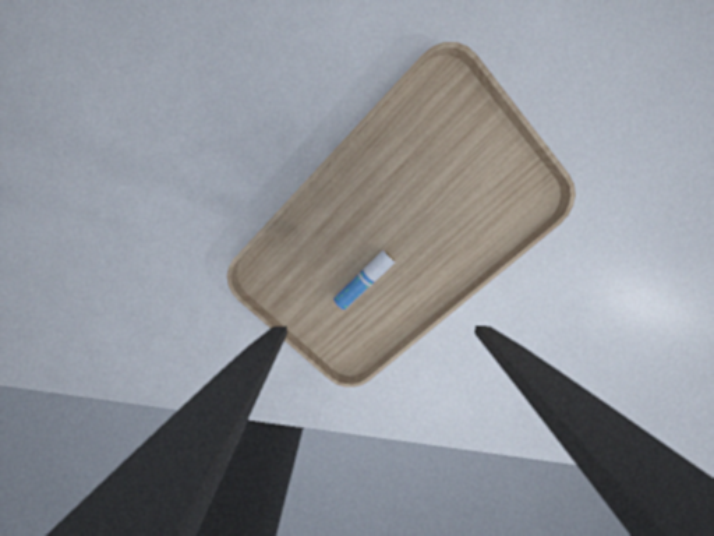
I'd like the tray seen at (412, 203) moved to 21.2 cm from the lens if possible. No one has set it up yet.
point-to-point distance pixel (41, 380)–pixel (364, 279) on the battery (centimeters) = 25.3
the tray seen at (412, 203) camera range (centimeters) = 17.4
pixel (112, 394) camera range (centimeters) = 22.1
